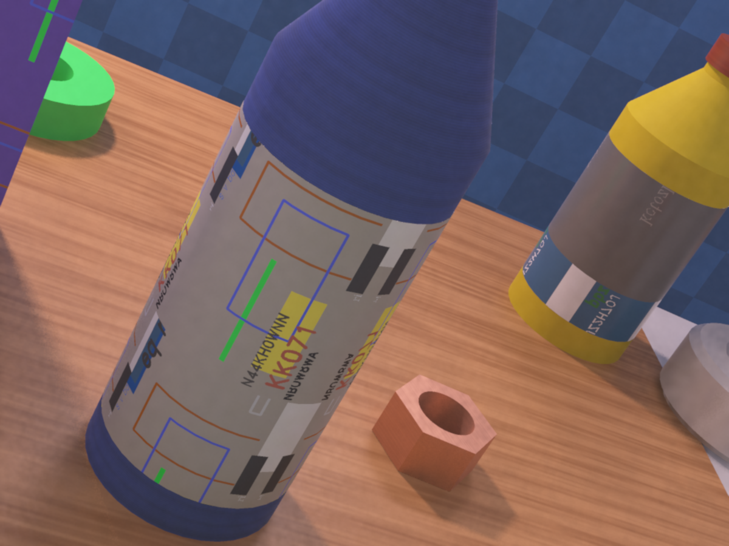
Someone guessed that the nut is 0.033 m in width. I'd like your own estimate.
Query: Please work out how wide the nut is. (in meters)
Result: about 0.04 m
